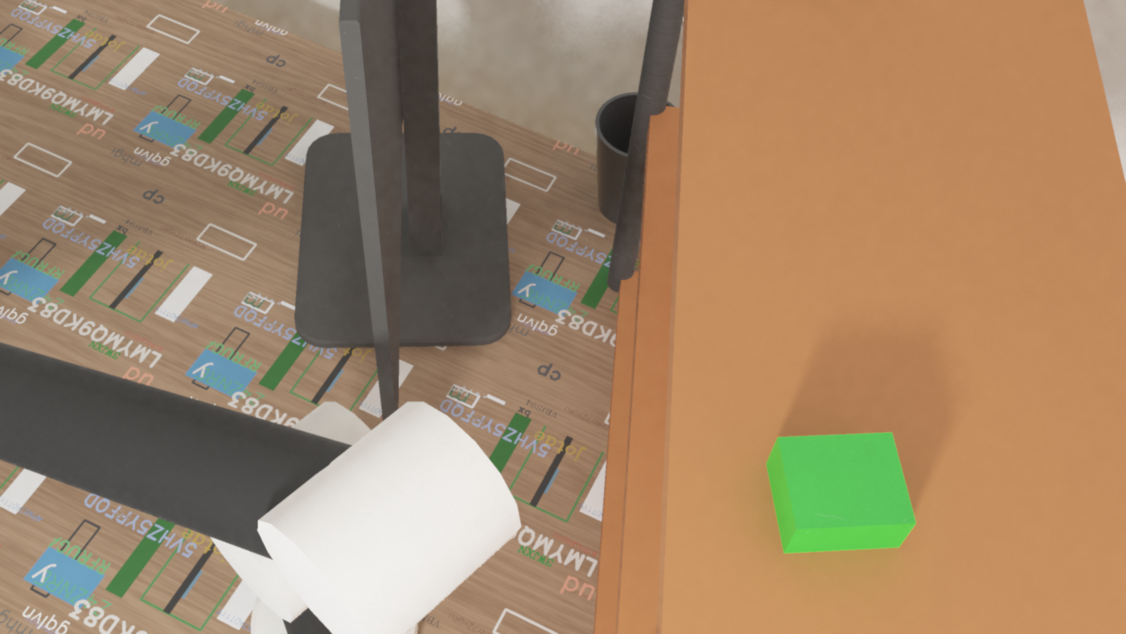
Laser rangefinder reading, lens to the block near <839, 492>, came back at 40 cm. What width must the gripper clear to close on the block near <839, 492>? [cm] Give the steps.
Distance from the camera = 40.0 cm (your figure)
Endpoints: (772, 495), (906, 488)
Span in the image = √((906 - 772)² + (495 - 488)²) = 134 px
Focal length ≈ 1220 px
Physical span = distance from the camera · span in the image / focal length = 40.0 · 134 / 1220 = 4.4 cm
